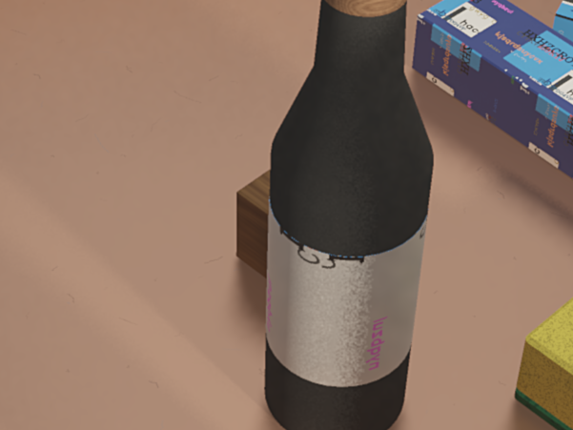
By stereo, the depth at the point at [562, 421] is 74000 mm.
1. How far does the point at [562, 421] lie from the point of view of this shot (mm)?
About 686 mm, going by the photo. Is 74000 mm a typo?
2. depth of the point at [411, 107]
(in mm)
581 mm.
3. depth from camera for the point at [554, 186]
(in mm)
794 mm.
